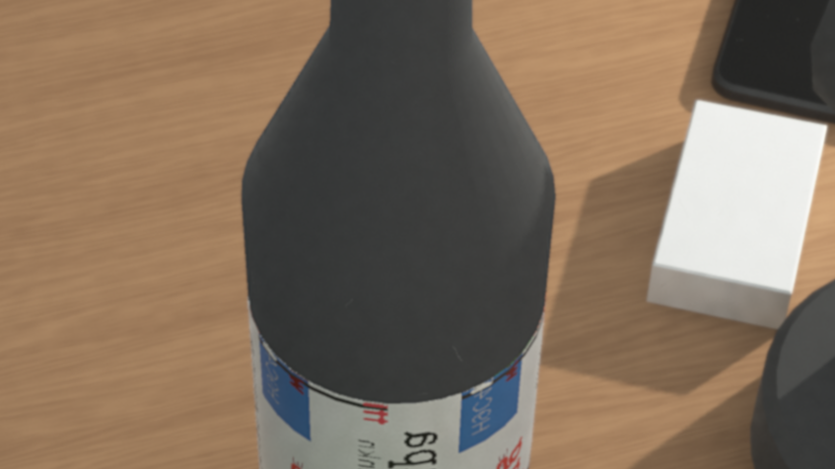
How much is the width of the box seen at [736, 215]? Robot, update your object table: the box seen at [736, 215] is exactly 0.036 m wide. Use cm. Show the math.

Actual size = 3.6 cm, as given
There's nothing to calculate: the width is 3.6 cm.
